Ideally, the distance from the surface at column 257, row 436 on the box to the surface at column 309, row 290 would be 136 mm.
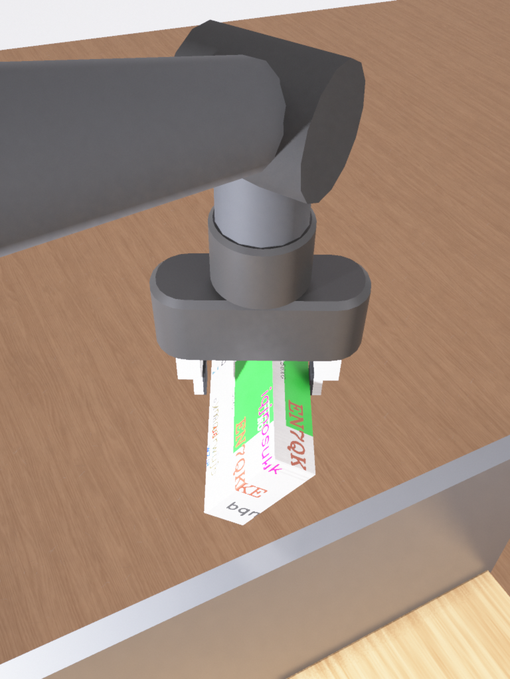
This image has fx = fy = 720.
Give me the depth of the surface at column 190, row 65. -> Its depth is about 292 mm.
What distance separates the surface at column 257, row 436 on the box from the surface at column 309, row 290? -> Around 117 mm.
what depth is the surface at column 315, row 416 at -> I'd say 2164 mm.
